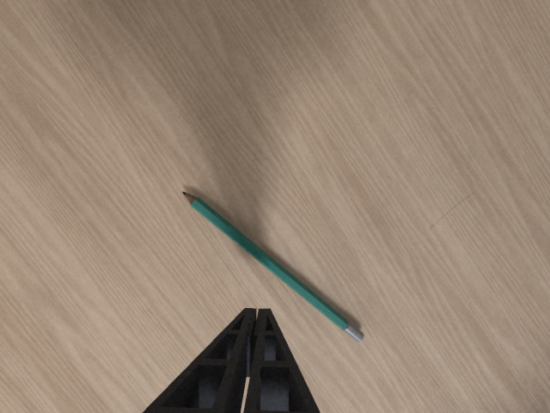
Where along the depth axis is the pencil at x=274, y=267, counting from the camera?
Along the camera's viewing axis, the pencil at x=274, y=267 is 14.5 centimetres out.
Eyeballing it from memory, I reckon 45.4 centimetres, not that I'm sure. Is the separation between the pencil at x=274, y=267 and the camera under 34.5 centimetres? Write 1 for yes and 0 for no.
1
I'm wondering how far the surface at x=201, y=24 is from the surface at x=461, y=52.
The vector from the surface at x=461, y=52 to the surface at x=201, y=24 has a length of 16.8 centimetres.
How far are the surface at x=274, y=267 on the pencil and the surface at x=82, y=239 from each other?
The segment joining the surface at x=274, y=267 on the pencil and the surface at x=82, y=239 has a length of 12 centimetres.
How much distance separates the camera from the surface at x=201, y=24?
The surface at x=201, y=24 has a depth from the camera of 14.3 centimetres.
